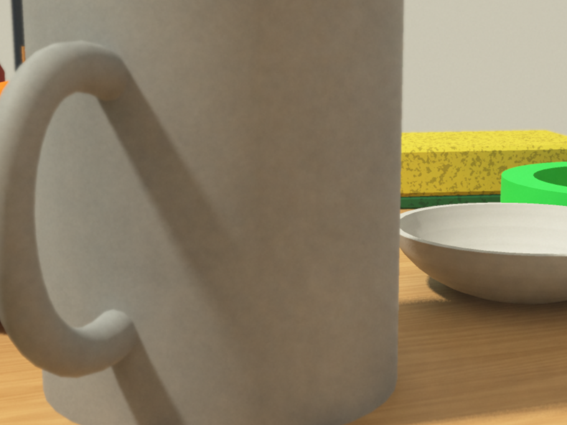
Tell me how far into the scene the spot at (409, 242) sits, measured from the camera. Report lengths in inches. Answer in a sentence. It's 12.5 inches away.
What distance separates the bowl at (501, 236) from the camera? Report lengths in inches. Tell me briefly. Approximately 14.6 inches.
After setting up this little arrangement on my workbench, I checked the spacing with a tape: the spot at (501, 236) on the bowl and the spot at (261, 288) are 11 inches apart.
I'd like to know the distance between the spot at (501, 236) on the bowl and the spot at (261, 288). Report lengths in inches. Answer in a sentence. It's 11 inches, as stated.
